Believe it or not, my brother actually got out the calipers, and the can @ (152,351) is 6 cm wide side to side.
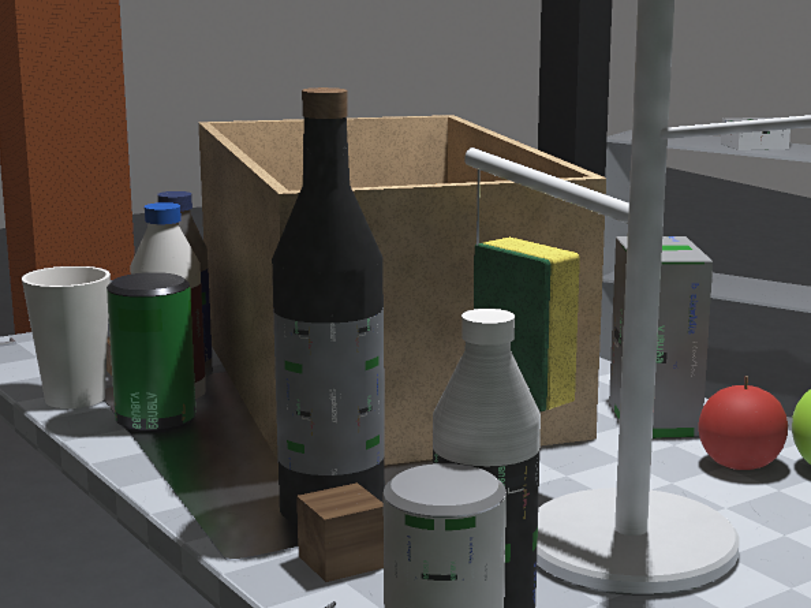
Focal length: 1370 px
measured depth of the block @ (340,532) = 83 cm
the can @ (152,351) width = 6 cm
